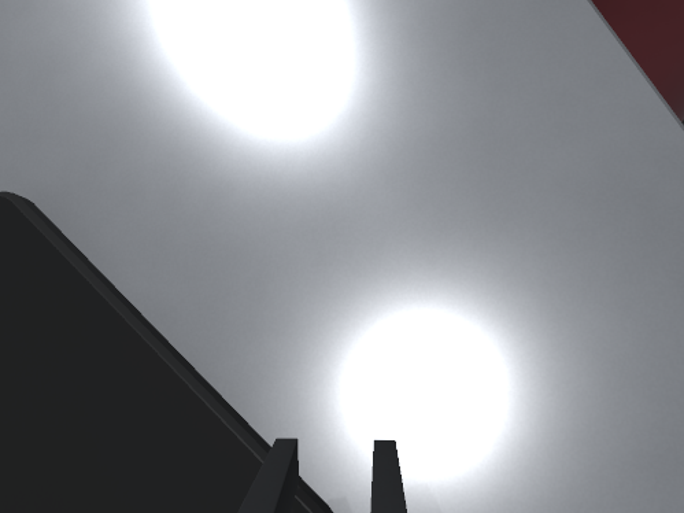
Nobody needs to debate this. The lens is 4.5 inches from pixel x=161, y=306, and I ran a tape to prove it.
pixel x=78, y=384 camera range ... 4.3 inches.
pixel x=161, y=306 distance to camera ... 4.5 inches.
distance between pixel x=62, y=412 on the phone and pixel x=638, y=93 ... 4.9 inches.
